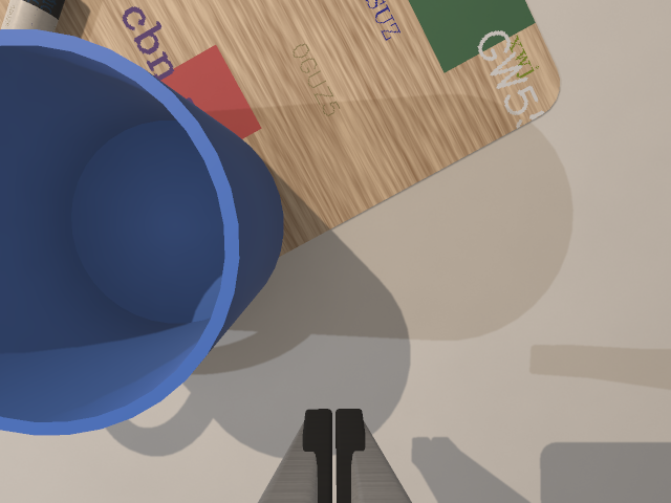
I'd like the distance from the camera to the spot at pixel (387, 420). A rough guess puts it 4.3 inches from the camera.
Approximately 7.1 inches.
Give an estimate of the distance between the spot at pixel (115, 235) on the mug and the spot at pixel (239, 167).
I'd say 3.4 inches.
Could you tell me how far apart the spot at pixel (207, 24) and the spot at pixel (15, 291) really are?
It's about 4.4 inches.
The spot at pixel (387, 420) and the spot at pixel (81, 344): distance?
Roughly 4.6 inches in a straight line.
